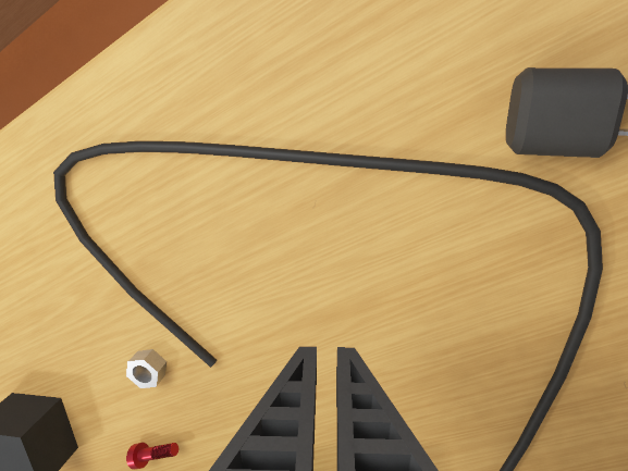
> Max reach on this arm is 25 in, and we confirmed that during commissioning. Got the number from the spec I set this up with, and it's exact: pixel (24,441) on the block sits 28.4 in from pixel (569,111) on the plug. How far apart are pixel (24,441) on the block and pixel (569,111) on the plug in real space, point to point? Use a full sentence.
A string stretched from pixel (24,441) on the block to pixel (569,111) on the plug would measure 28.4 in.
